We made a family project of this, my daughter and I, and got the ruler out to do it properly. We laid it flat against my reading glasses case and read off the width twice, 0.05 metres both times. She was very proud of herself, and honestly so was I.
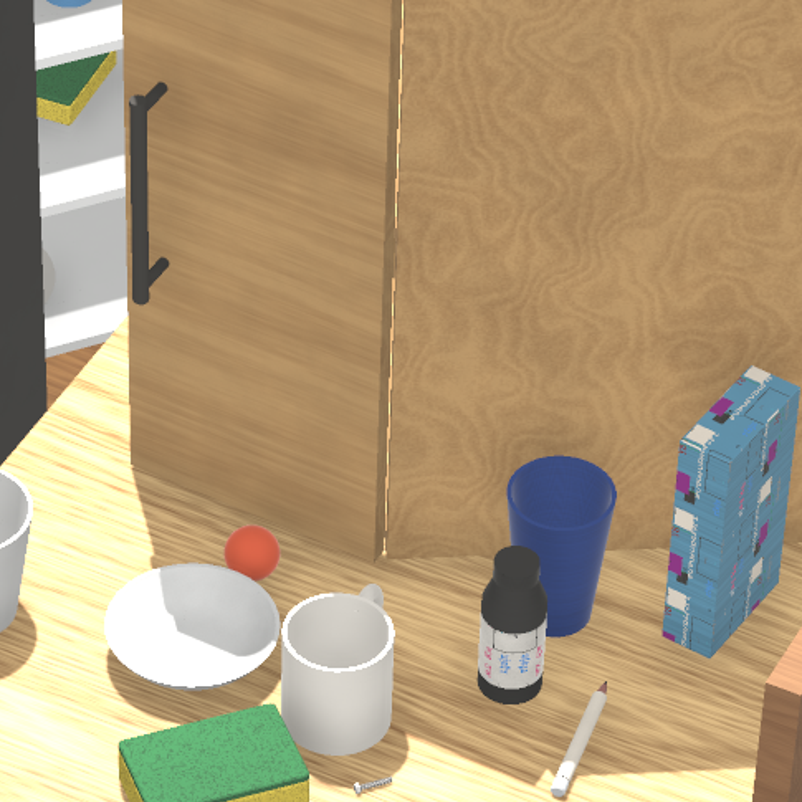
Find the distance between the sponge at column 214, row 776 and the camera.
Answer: 3.13 metres
